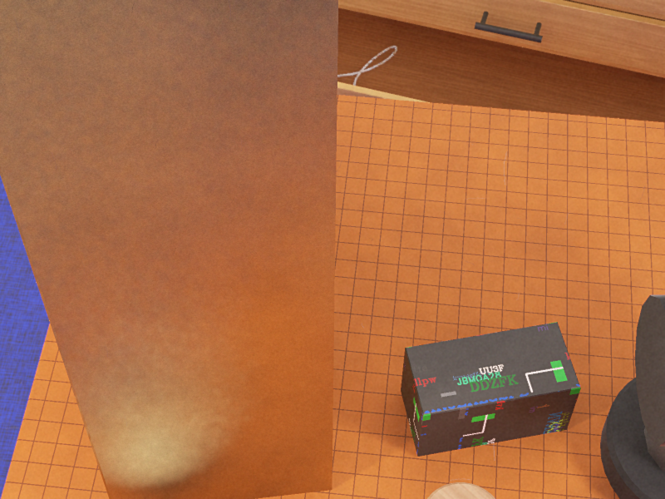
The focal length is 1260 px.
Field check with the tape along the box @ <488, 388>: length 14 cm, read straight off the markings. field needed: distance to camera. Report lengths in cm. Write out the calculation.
Actual size ≈ 14.0 cm (as stated)
Endpoints: (403, 403), (574, 372)
Size in the image = √((574 - 403)² + (403 - 372)²) = 174 px
Distance = focal length · actual size / size in the image = 1260 · 14.0 / 174 = 101.4 cm
